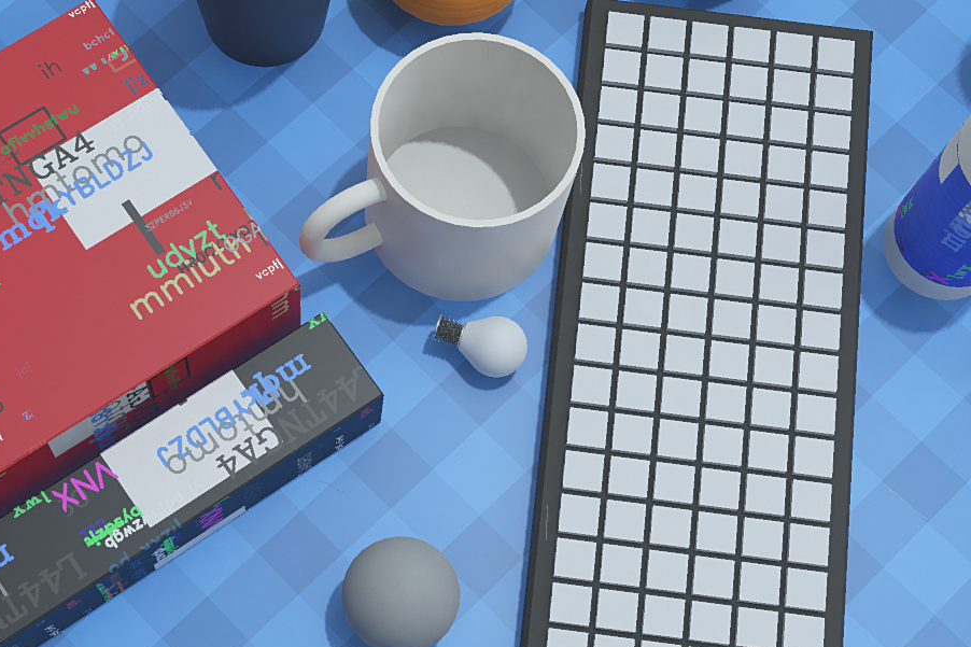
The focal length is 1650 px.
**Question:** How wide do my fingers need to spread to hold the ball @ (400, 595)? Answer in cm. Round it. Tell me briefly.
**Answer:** My estimate is 5 cm.

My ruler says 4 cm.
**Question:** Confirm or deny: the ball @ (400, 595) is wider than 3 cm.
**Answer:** Yes.

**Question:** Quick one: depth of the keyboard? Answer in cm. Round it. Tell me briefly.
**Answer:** 60 cm from the camera.

